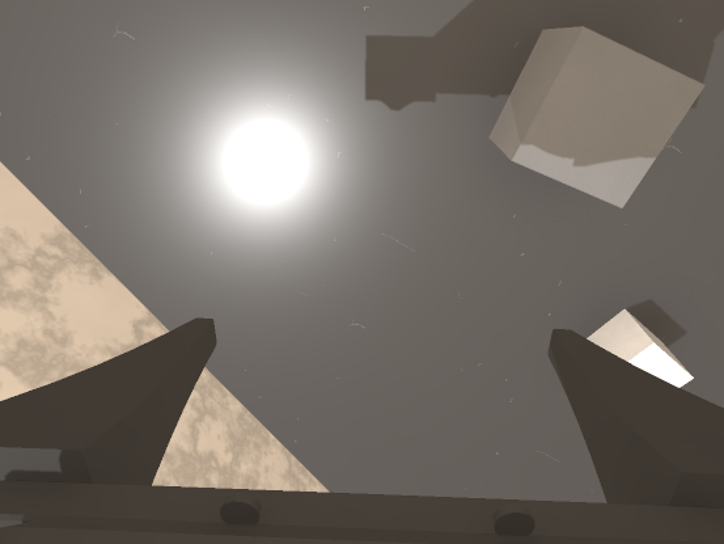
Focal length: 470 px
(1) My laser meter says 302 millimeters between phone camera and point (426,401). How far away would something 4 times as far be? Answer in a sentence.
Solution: Going by the figure you gave, it's 1208 millimeters.
